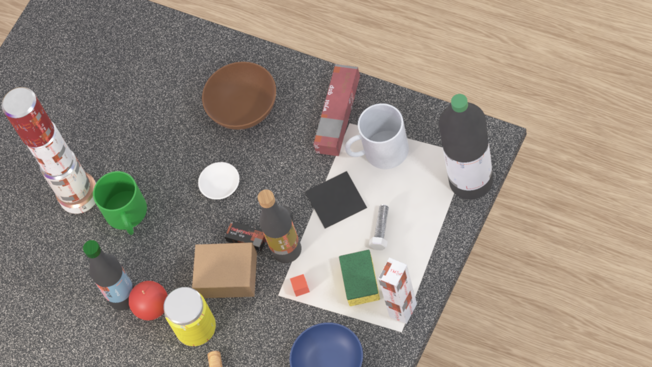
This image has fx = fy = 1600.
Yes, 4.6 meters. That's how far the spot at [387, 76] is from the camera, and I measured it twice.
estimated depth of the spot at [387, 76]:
4.6 meters
